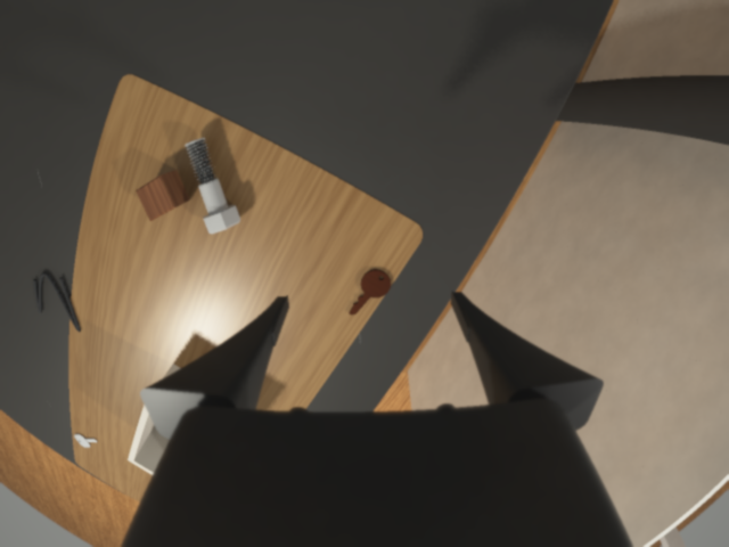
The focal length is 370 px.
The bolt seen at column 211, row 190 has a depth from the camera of 24 cm.
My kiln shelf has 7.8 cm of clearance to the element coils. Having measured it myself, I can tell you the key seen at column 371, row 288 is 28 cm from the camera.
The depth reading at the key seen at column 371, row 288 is 28 cm.
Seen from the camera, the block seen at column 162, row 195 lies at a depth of 23.1 cm.
